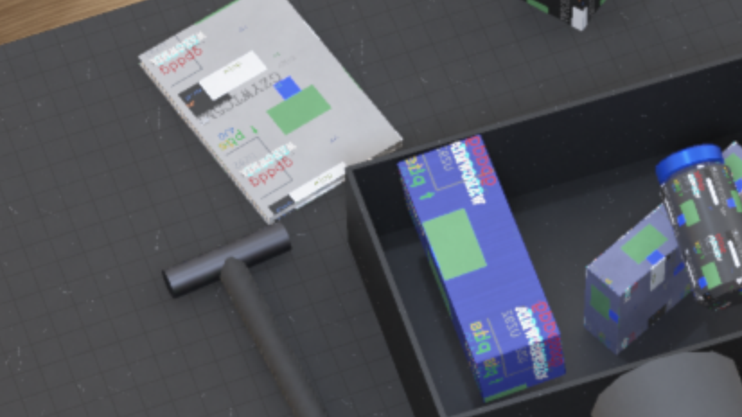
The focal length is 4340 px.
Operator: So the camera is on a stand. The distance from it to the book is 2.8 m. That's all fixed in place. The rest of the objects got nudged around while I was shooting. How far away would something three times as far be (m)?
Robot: 8.4 m
